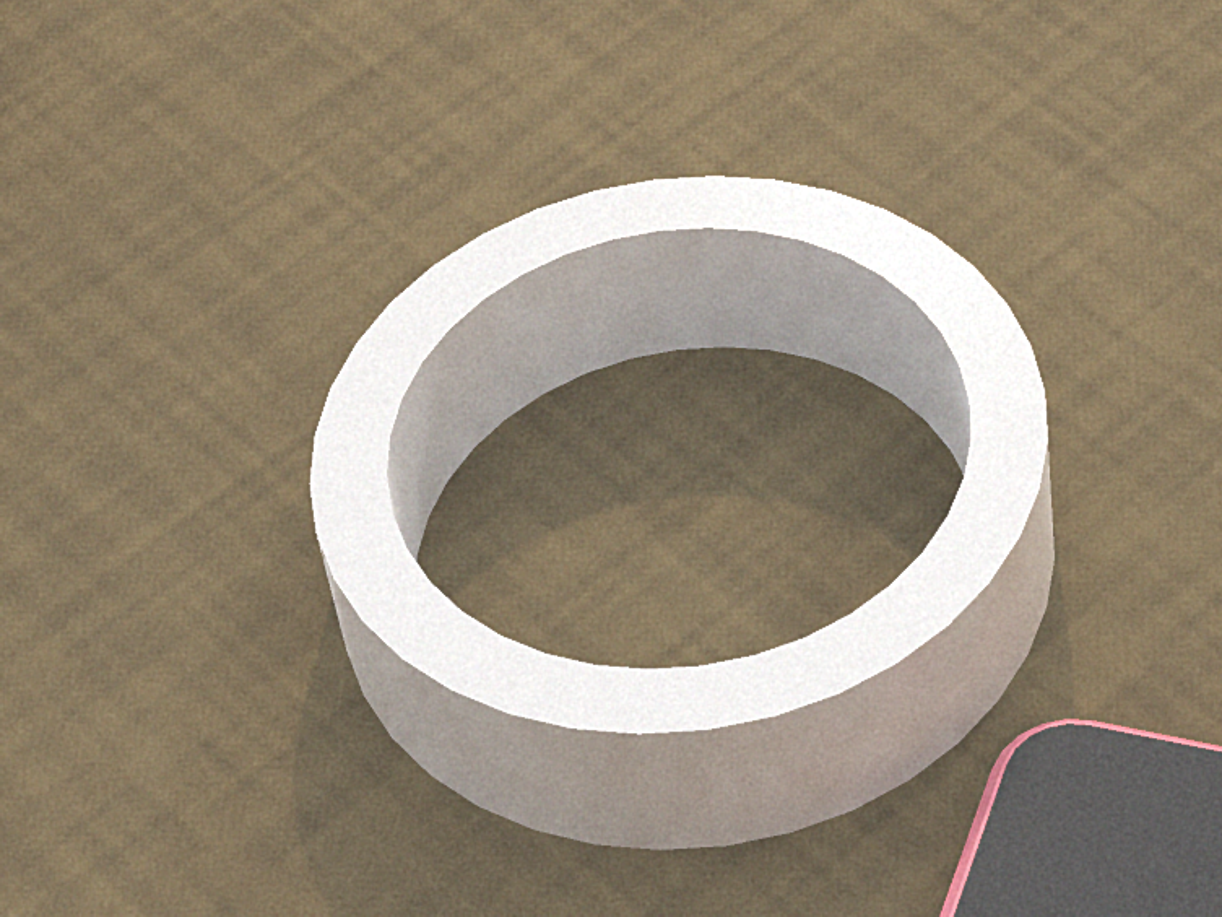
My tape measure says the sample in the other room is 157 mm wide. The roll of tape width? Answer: 94 mm
